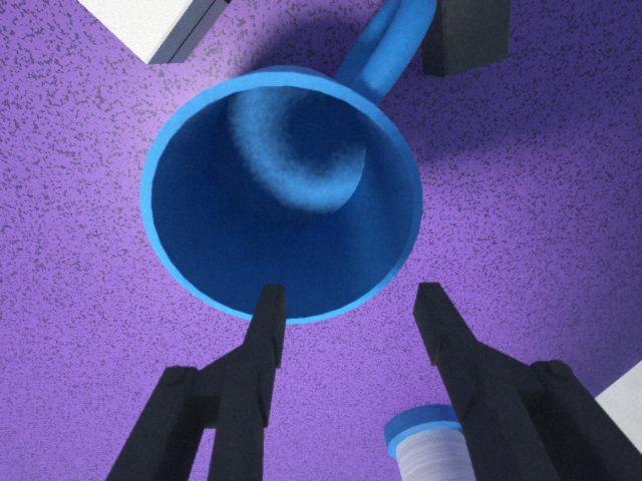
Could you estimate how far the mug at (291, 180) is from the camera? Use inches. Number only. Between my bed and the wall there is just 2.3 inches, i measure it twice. 6.5
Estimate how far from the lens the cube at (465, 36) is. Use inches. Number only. 4.6
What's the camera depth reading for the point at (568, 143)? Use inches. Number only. 6.7
